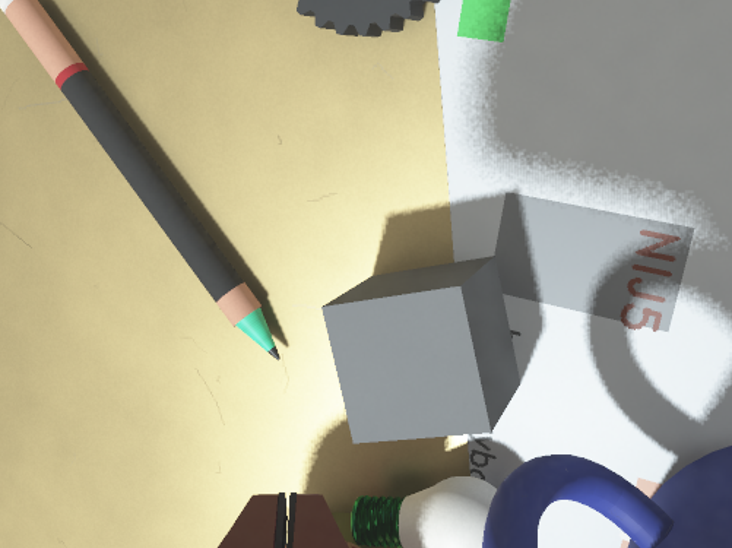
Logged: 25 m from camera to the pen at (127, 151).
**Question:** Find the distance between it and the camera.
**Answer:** It looks closer to 25.1 cm, so I'd double-check that 25 m.

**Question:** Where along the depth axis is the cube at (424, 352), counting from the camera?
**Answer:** 20.4 cm

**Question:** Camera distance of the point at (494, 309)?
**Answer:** 22.2 cm

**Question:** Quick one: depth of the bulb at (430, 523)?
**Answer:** 22.7 cm

